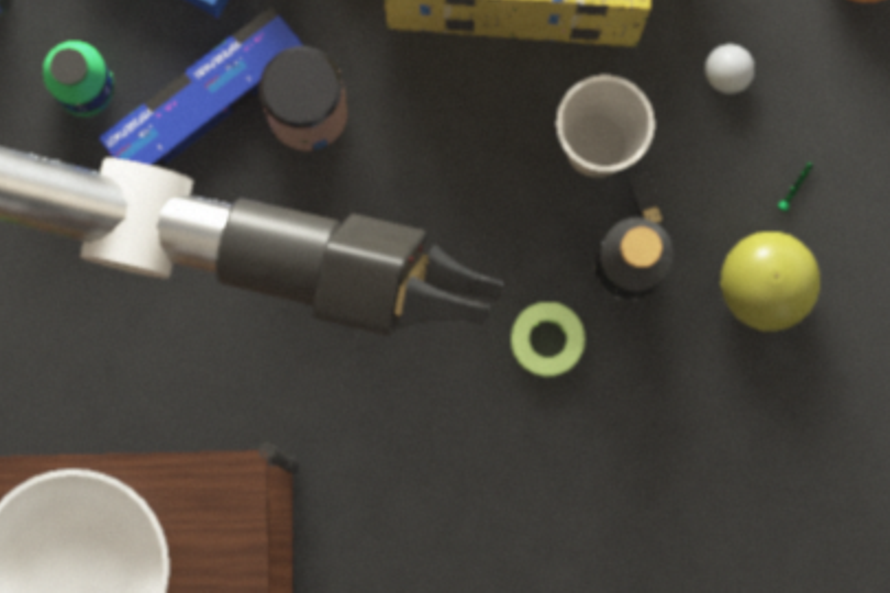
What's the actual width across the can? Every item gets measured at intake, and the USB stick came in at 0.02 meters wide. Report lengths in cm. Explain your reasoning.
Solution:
Depth ≈ 212.4 cm
Edge pixels: (265, 111), (342, 85)
Apparent size = √((342 − 265)² + (111 − 85)²) = 81 px
Focal length ≈ 2700 px
Physical size = depth × apparent size / focal length = 212.4 × 81 / 2700 = 6.4 cm
